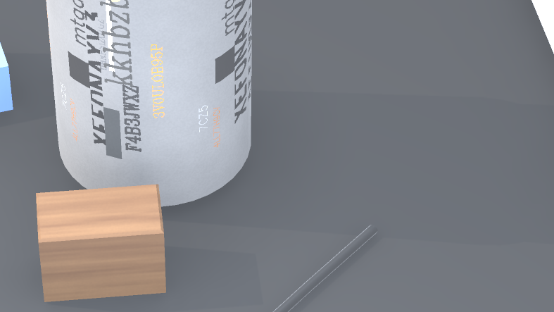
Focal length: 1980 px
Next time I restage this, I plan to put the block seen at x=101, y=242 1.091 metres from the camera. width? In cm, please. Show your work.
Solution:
Distance from the camera ≈ 65.2 cm
Edge pixels: (38, 247), (163, 238)
Span in pixels = √((163 - 38)² + (247 - 238)²) = 125 px
True span = distance from the camera × span in pixels / focal length = 65.2 × 125 / 1980 = 4.1 cm
